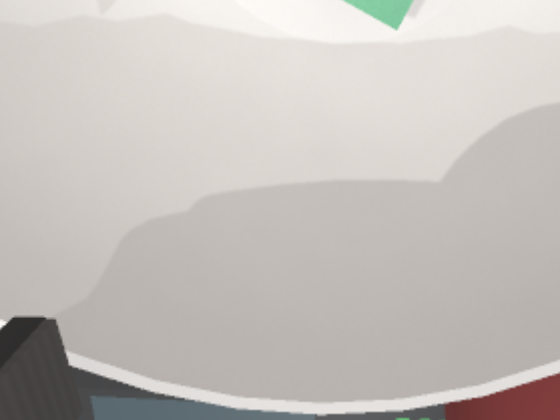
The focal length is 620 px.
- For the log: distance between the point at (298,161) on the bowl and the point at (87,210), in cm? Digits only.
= 4.5
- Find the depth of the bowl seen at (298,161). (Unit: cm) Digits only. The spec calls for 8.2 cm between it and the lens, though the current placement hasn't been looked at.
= 14.4
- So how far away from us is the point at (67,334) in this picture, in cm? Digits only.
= 11.5
